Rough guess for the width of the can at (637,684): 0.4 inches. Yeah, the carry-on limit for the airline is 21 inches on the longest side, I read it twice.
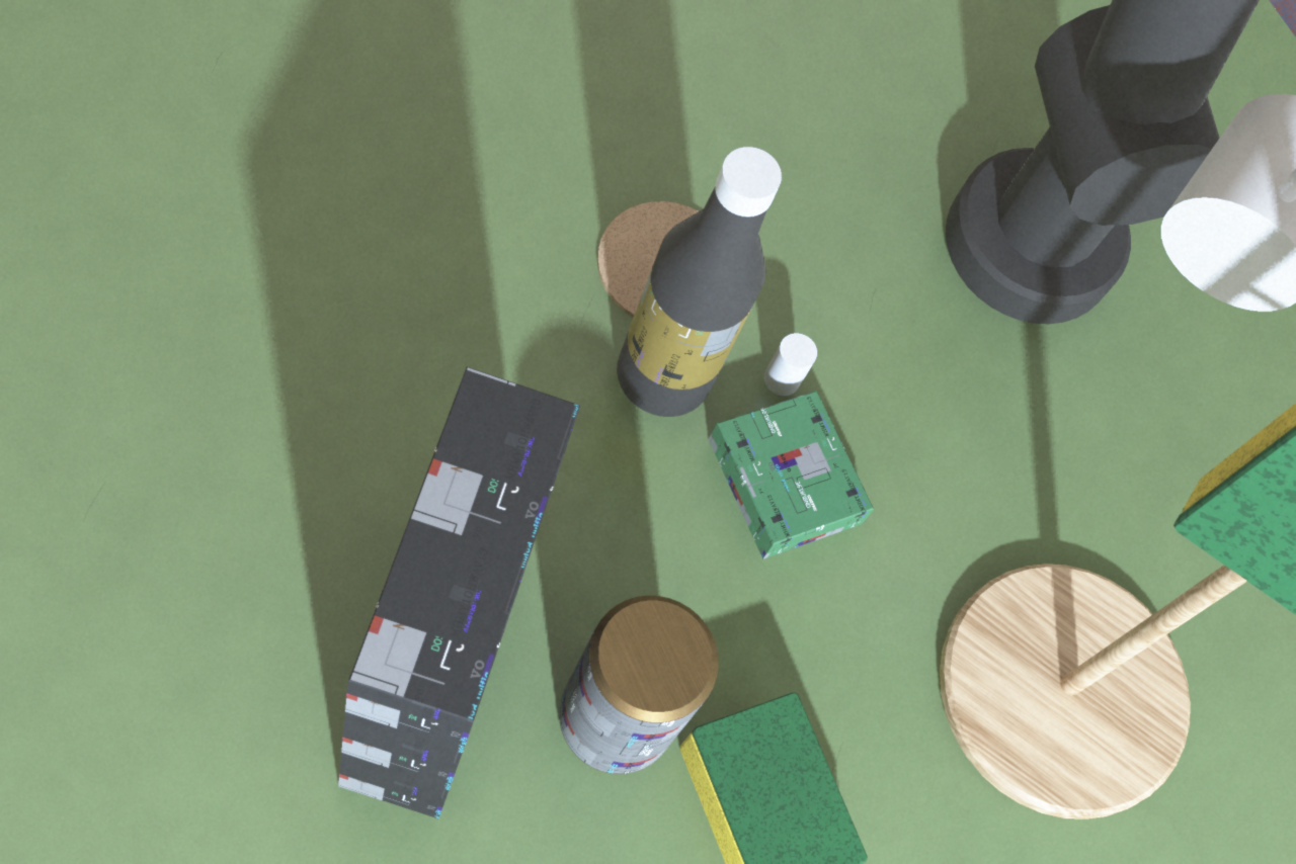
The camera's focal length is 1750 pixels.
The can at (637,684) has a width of 2.4 inches.
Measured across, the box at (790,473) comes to 2.8 inches.
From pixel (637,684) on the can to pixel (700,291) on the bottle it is 8.4 inches.
